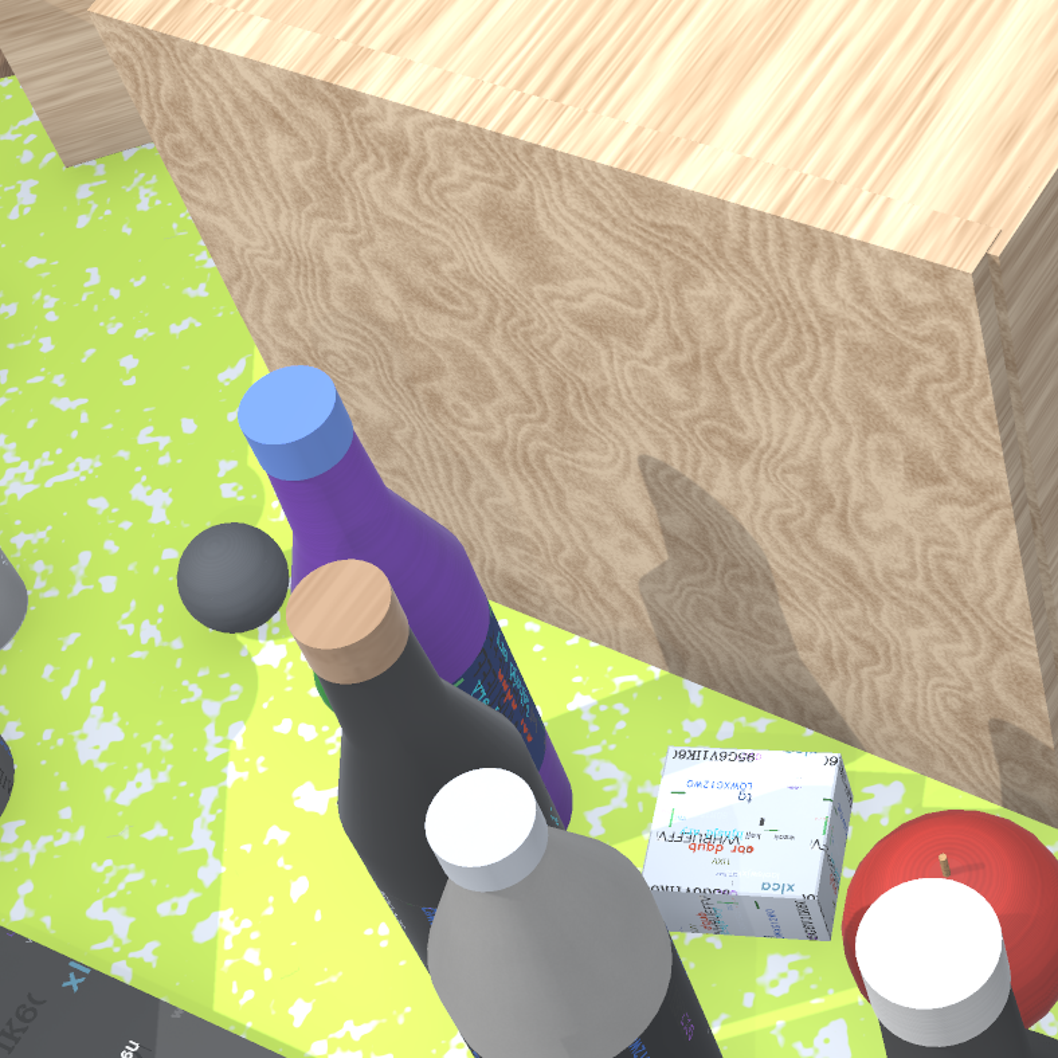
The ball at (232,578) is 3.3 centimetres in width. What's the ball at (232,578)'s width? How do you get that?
Real span = 3.3 cm, as given
There's nothing to calculate: the width is 3.3 cm.
